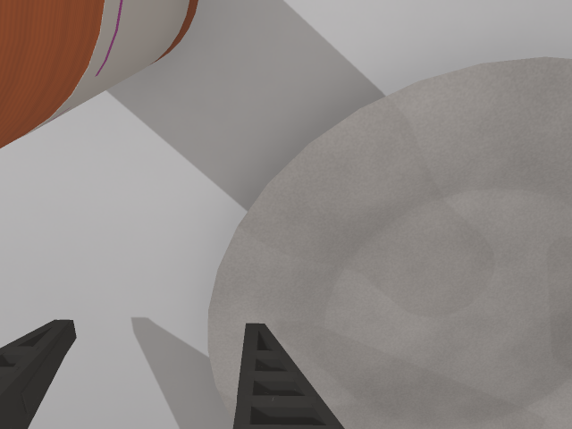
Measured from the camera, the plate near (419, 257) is 0.15 metres away.
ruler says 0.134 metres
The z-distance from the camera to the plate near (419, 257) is 0.134 metres.
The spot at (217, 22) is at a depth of 0.108 metres.
